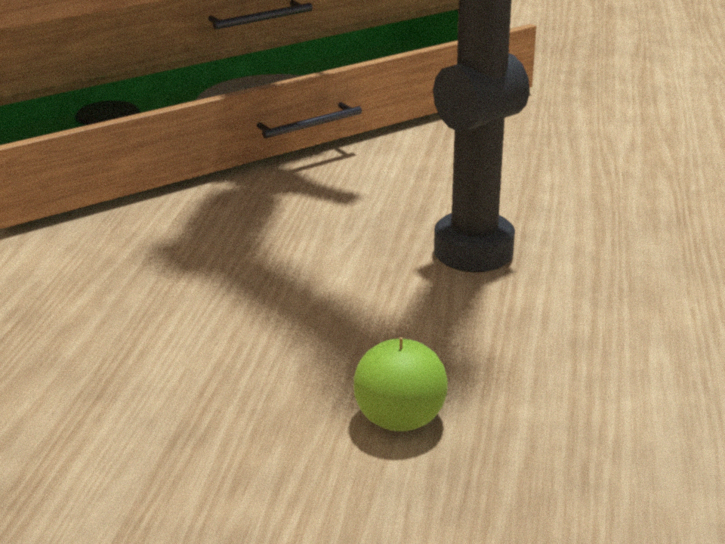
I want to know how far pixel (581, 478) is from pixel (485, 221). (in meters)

Around 0.352 m.

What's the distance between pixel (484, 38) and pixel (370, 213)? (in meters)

Around 0.299 m.

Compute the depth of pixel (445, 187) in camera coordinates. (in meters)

Around 1.321 m.

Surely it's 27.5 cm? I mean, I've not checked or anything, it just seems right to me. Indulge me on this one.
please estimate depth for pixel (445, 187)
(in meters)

Around 1.321 m.

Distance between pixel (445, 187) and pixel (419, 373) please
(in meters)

Around 0.492 m.

